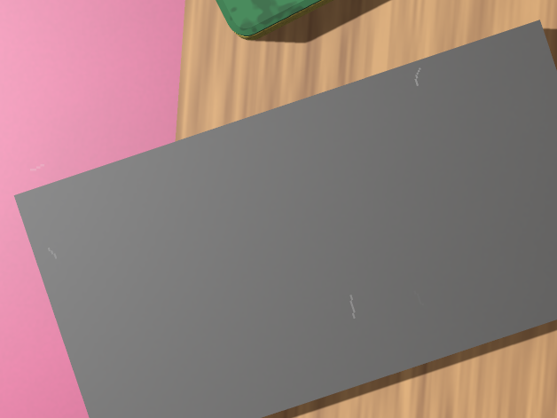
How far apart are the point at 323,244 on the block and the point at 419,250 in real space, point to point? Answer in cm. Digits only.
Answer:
1.4
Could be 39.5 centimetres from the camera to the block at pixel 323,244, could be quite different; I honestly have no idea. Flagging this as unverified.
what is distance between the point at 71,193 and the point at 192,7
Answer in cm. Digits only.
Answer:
4.8
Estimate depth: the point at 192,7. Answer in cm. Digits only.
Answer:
40.8
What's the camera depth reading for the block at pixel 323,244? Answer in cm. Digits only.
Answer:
37.3
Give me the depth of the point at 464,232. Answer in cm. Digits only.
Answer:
37.3
